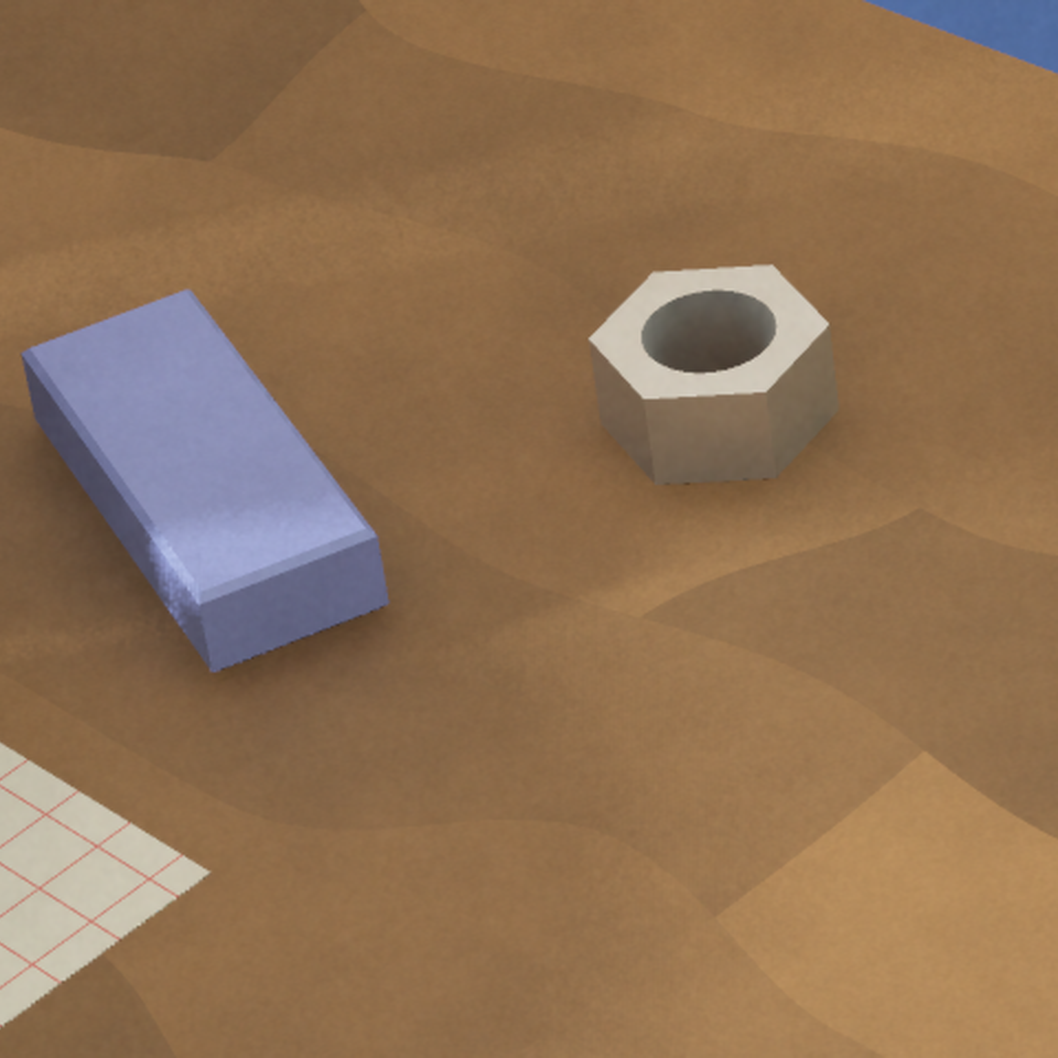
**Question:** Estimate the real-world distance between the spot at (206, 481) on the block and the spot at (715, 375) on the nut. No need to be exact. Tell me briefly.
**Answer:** 8 centimeters or so.

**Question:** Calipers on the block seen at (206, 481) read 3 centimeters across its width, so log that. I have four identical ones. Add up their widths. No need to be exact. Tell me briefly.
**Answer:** It works out to 12 centimeters.

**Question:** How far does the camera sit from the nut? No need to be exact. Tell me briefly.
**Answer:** The depth is 91 centimeters.

